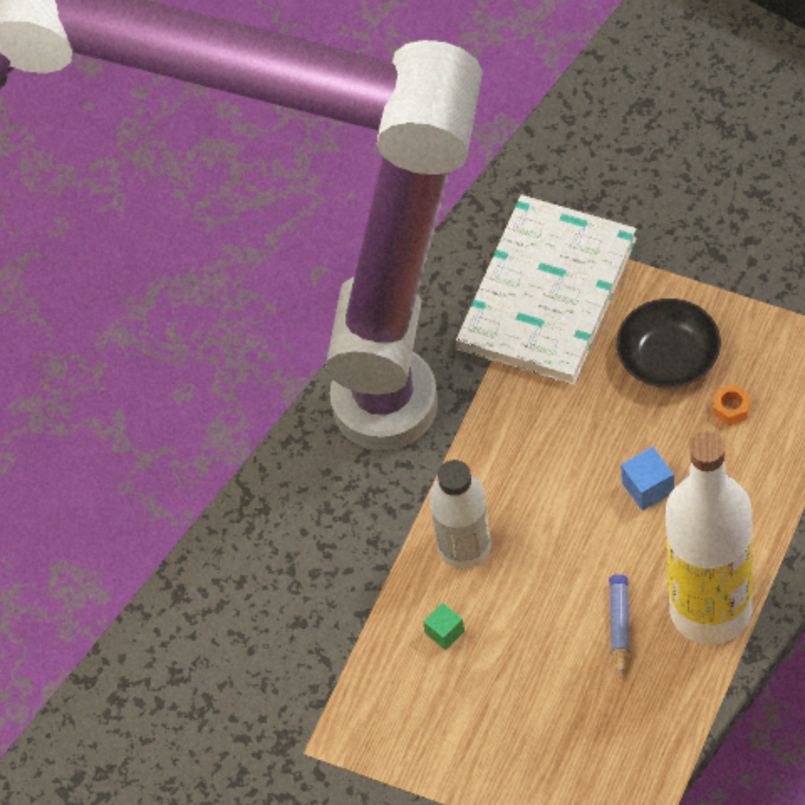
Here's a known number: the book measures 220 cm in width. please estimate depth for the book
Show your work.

220 cm can't be right, so I'll go by the picture.
Physical span ≈ 12.2 cm
Endpoints: (489, 265), (602, 313)
Apparent span = √((602 - 489)² + (313 - 265)²) = 123 px
Focal length ≈ 3820 px
Distance = focal length · physical span / apparent span = 3820 · 12.2 / 123 = 378.9 cm
